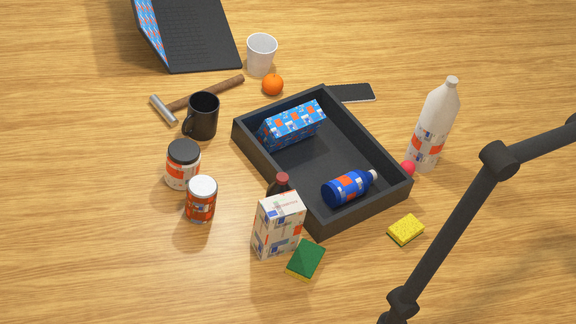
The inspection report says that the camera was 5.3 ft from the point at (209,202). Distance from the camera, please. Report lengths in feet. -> 5.3 ft
